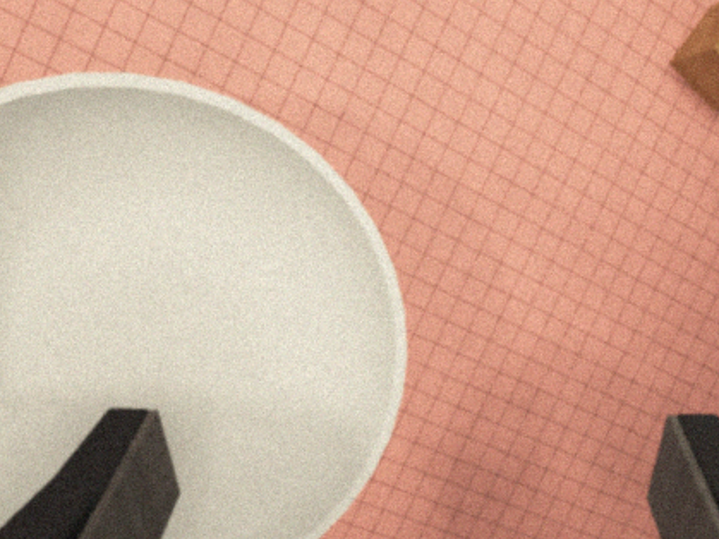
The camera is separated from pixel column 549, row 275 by 22.3 centimeters.
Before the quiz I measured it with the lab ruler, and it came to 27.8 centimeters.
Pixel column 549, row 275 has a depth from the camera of 27.8 centimeters.
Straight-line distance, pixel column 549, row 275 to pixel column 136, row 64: 17.3 centimeters.
